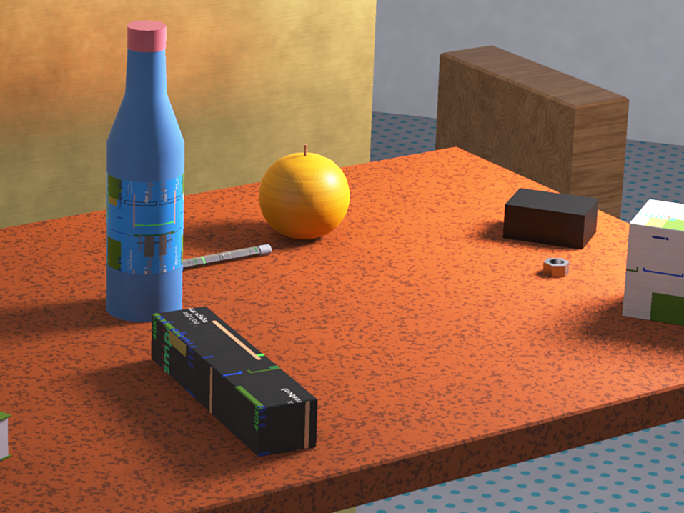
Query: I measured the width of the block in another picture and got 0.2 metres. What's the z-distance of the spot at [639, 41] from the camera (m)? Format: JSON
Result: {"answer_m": 4.9}
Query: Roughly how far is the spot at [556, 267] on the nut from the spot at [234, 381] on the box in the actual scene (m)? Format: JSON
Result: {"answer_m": 0.42}
